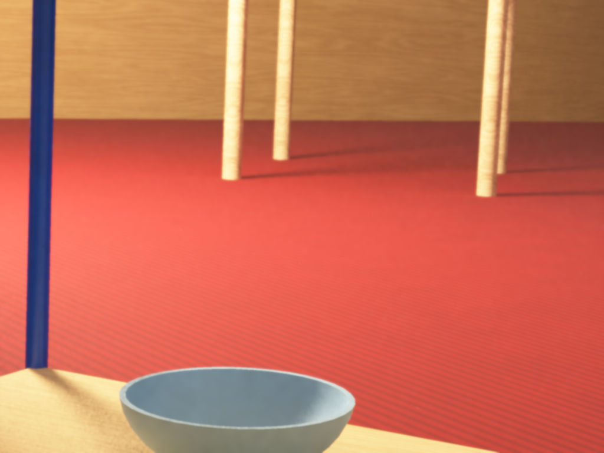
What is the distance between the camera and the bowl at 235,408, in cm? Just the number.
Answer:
68.8
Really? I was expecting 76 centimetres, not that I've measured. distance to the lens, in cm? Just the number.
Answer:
68.8
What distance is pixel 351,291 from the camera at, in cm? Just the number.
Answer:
118.6
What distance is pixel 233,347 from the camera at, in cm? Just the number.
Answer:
95.5
